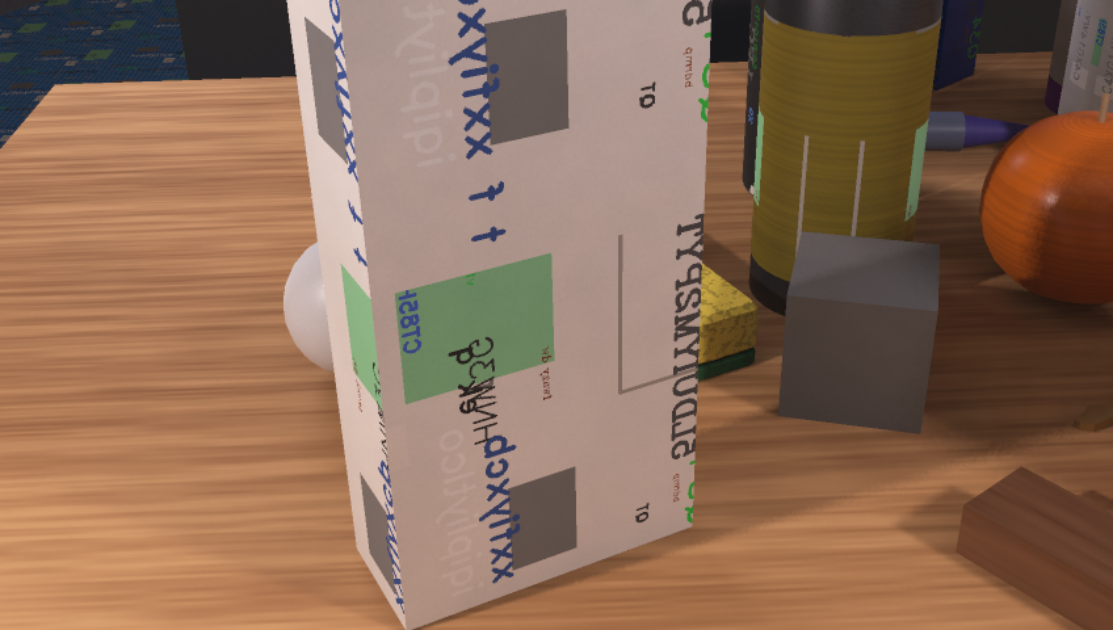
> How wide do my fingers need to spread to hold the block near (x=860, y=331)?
1.8 in.
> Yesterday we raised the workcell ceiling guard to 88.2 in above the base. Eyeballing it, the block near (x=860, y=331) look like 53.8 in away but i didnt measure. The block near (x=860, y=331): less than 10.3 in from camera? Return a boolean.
False
